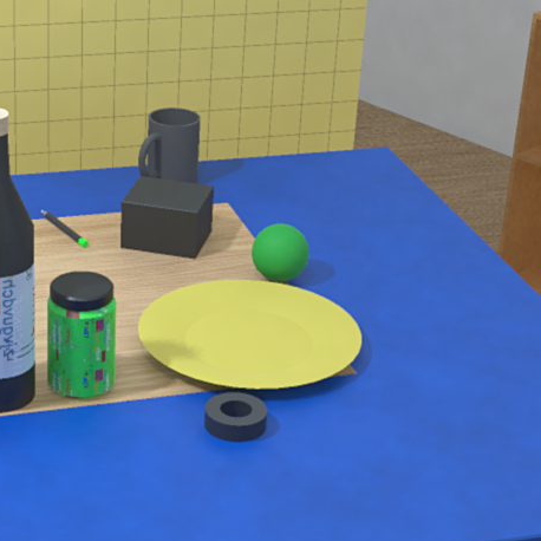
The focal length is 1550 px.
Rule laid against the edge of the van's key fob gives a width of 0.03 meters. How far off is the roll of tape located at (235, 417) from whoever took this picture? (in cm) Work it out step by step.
Real span: about 6.0 cm
Edges: (204, 416), (266, 416)
Span in the image = 266 - 204 = 62 px
Depth = focal length * real span / span in the image = 1550 * 6.0 / 62 = 150.0 cm
